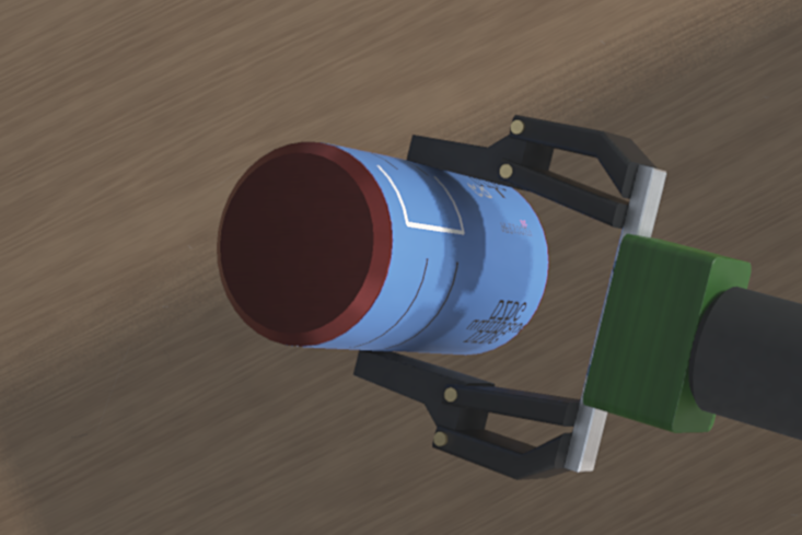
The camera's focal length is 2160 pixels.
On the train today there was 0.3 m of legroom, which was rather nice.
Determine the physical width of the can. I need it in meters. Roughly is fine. around 0.06 m
